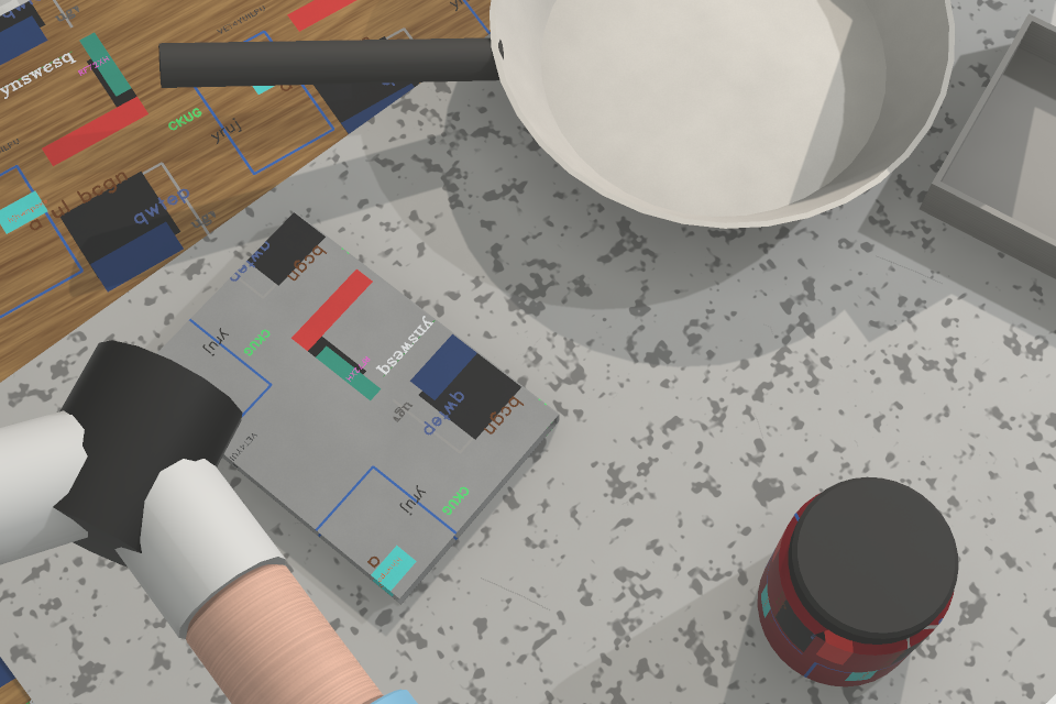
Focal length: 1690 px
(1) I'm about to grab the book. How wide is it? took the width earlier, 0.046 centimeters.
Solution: I think there's been a mix-up: it looks like 12 centimeters, not 0.046 centimeters.
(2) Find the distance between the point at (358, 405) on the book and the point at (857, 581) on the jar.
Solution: 26 centimeters
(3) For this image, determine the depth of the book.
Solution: 82.5 centimeters
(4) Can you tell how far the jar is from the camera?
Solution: 70.8 centimeters
